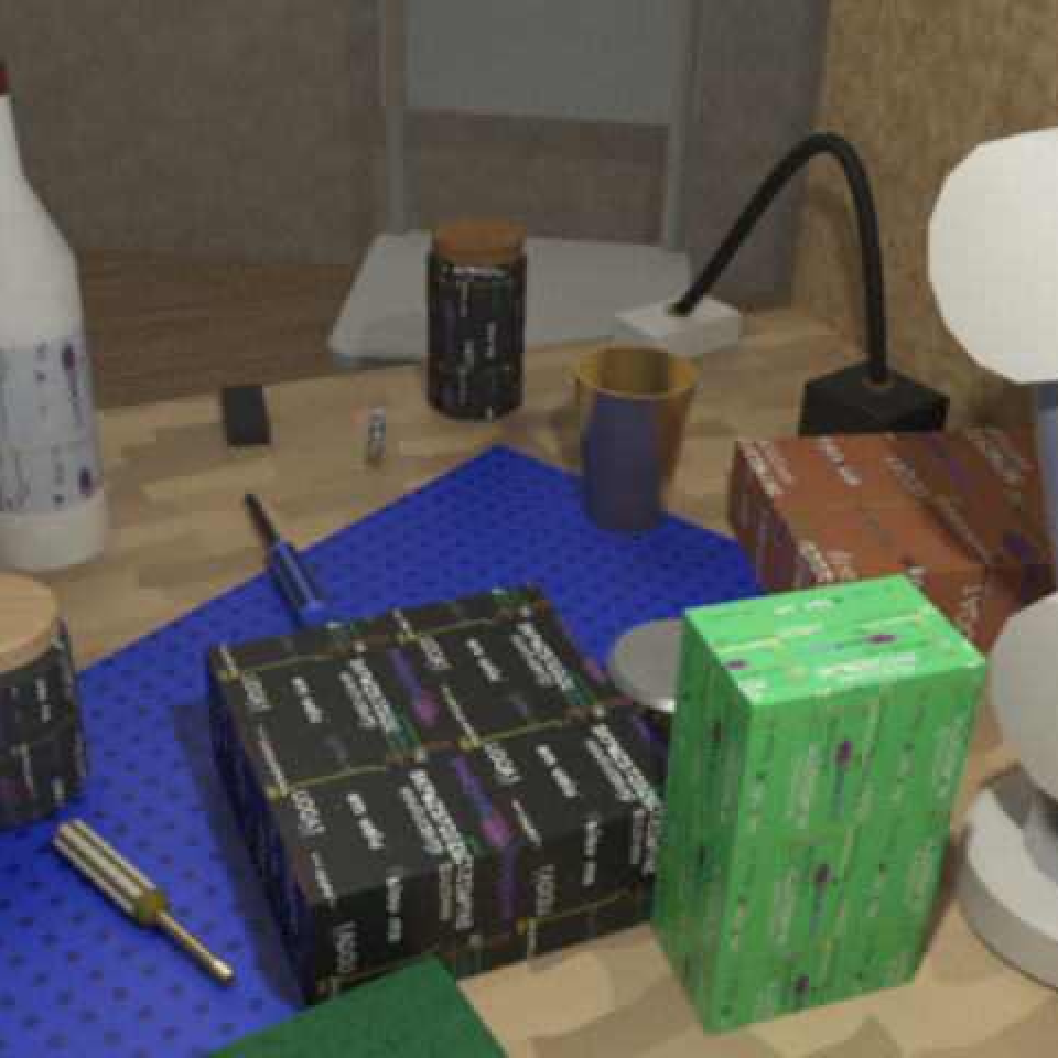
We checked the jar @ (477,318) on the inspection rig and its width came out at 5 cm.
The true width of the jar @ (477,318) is 5 cm.
